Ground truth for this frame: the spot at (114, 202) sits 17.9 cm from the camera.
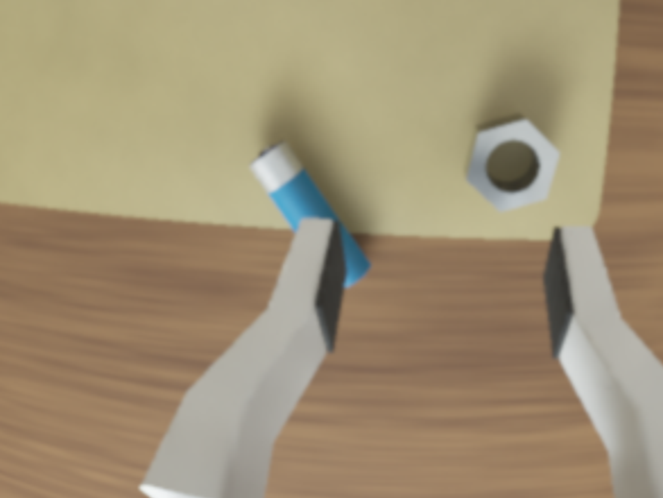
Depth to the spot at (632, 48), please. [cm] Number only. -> 13.2
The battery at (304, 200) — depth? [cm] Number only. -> 15.3
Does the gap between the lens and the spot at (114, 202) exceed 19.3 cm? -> No
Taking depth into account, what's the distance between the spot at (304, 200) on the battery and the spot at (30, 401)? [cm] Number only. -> 17.6
